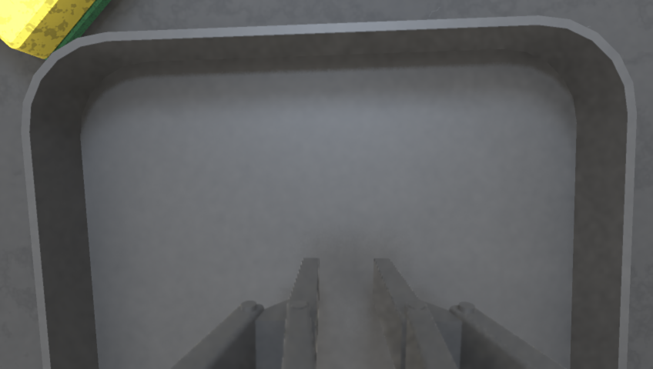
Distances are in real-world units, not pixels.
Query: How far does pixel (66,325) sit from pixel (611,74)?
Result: about 27.5 cm
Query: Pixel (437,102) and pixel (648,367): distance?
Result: about 18.3 cm
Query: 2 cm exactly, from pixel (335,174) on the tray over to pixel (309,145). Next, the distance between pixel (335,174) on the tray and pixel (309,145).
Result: 2 cm
